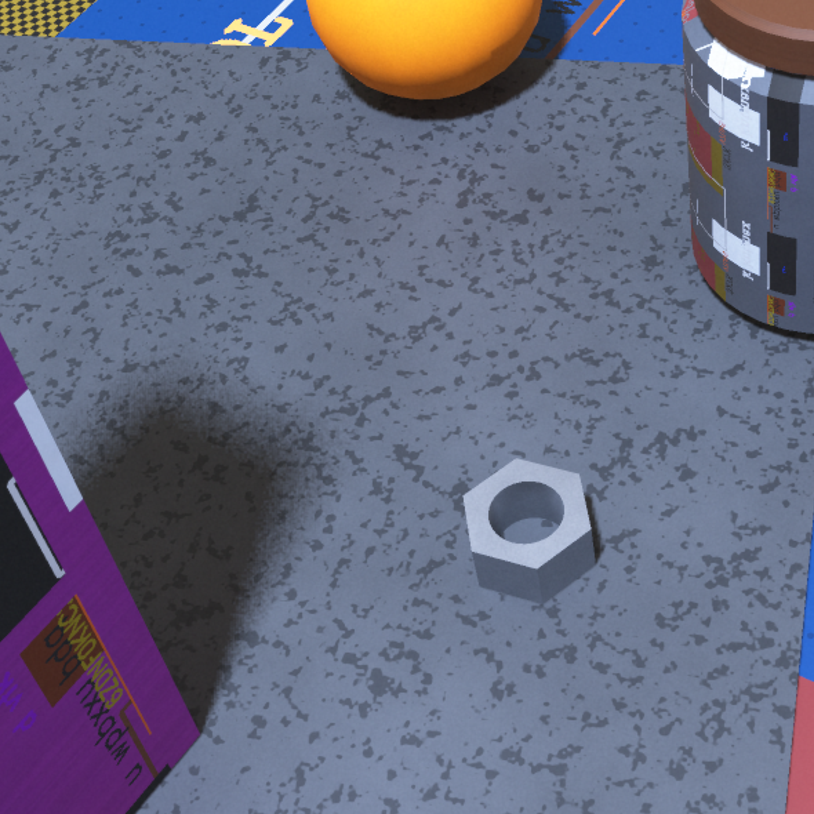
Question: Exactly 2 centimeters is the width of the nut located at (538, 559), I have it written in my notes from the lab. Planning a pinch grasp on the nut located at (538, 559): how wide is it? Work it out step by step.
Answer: True span ≈ 2.0 cm, as given
There's nothing to calculate: the width is 2.0 cm.
